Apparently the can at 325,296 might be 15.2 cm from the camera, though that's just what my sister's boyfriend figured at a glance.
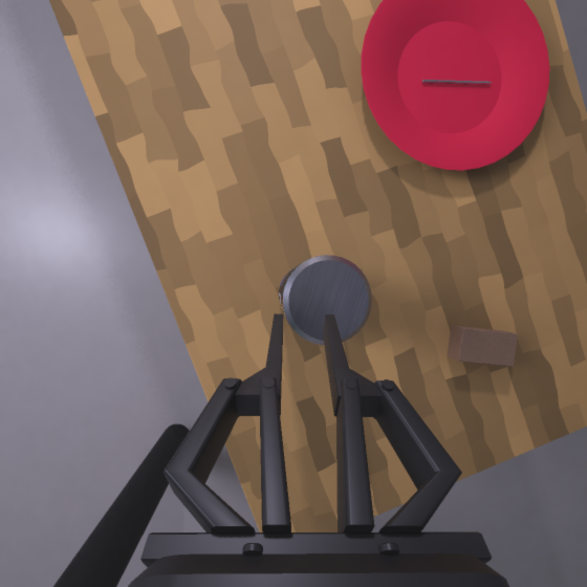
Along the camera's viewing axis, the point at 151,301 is 90.3 cm out.
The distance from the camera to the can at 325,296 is 20.4 cm.
